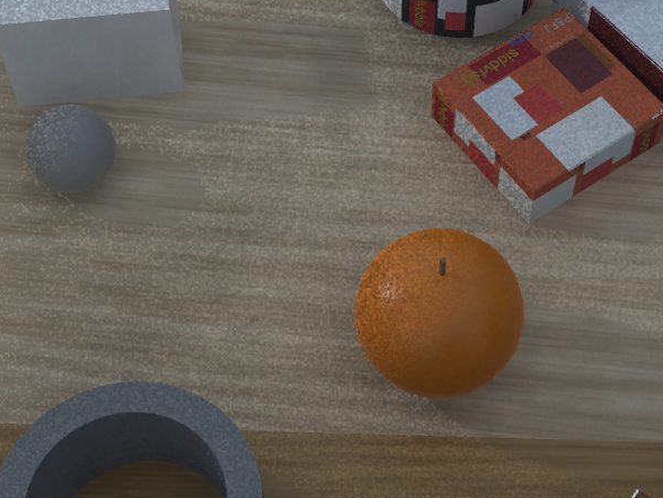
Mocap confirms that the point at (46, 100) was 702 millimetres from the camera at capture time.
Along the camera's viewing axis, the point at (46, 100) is 702 millimetres out.
